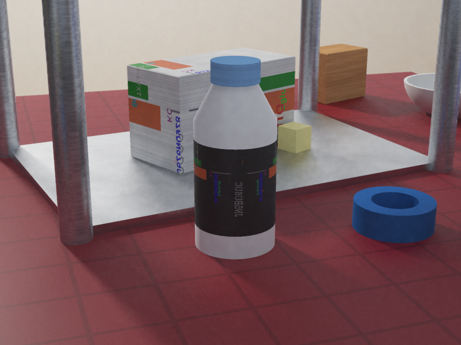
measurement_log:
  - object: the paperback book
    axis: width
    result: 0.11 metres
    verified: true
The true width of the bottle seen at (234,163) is 0.05 metres.
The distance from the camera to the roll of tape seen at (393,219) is 0.482 metres.
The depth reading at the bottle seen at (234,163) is 0.441 metres.
